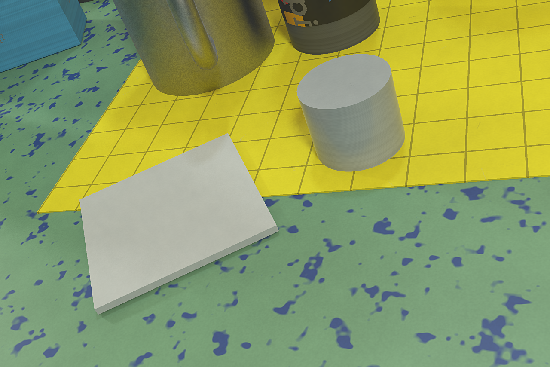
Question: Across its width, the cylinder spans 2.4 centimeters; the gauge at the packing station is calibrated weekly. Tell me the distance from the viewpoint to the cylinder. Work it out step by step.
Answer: Actual size ≈ 2.4 cm, as given
Opposite edges: (308, 127), (397, 98)
Size in the image = √((397 − 308)² + (127 − 98)²) = 94 px
Focal length ≈ 680 px
Depth = focal length × actual size ÷ size in the image = 680 × 2.4 ÷ 94 = 17.4 cm
